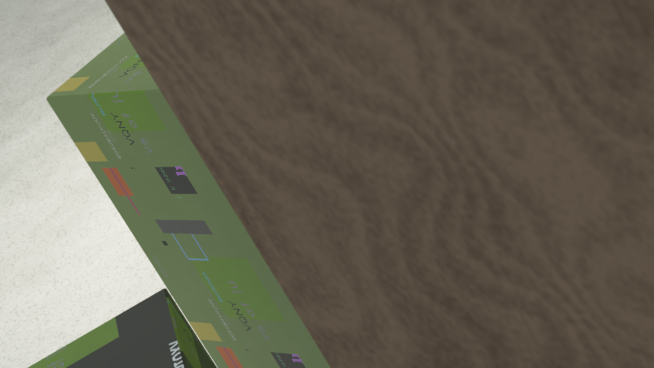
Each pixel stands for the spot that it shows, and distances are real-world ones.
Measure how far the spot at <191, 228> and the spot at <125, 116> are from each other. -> roughly 2.3 inches
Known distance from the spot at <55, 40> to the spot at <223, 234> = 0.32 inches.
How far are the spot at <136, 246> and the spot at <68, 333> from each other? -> roughly 3.5 inches
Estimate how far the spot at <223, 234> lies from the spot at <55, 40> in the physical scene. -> That 0.32 inches doesn't fit this picture. I'd estimate 38.1 inches.
